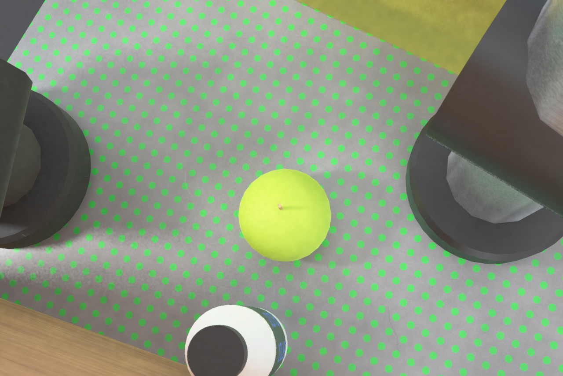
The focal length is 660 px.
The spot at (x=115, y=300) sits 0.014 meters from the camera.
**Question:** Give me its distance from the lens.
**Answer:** About 0.488 meters, going by the photo. Is 0.014 meters a typo?

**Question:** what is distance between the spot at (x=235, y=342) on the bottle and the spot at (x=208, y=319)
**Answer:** Around 0.037 meters

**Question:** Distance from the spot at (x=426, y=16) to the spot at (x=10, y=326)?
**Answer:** Around 0.415 meters

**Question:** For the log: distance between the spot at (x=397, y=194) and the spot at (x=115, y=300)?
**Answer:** Around 0.221 meters

